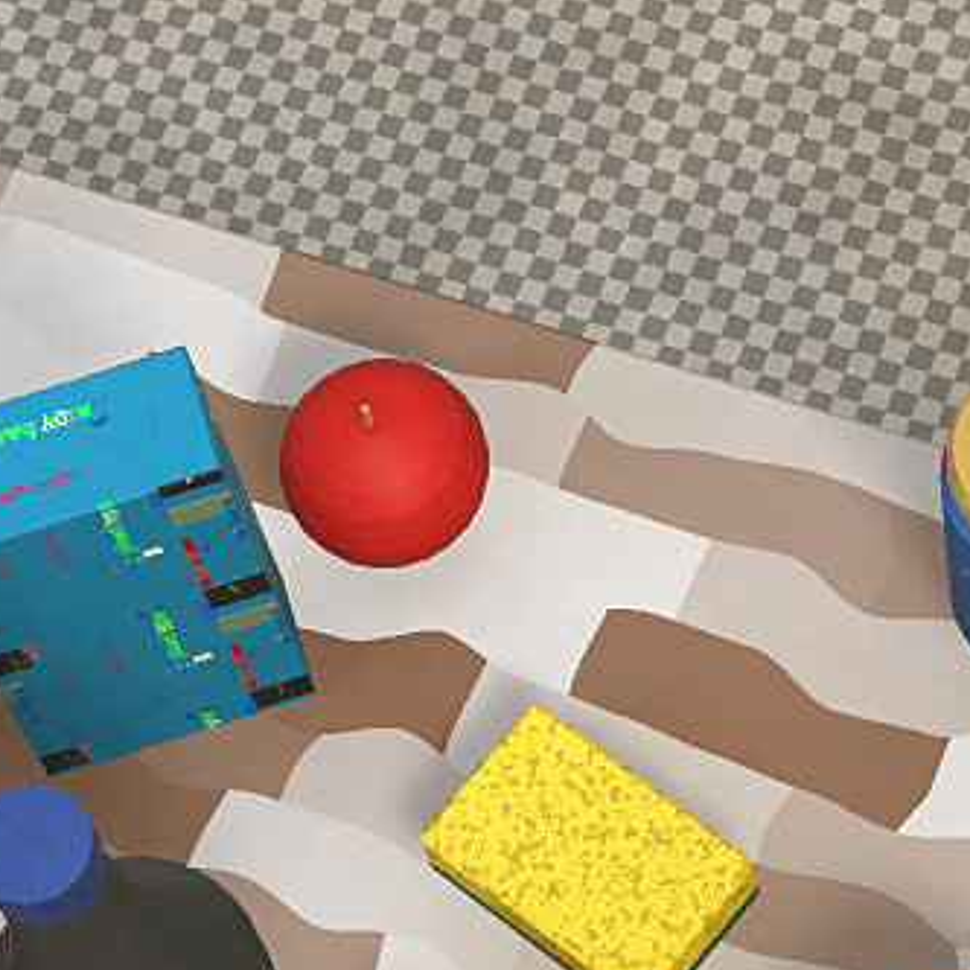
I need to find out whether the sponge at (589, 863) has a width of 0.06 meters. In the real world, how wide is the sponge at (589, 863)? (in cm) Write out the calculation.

Depth ~ 137.9 cm
Edge pixels: (530, 942), (649, 784)
Apparent span = sqrt((649 - 530)**2 + (942 - 784)**2) = 198 px
Focal length ~ 4690 px
Actual span = depth * apparent span / focal length = 137.9 * 198 / 4690 = 5.8 cm
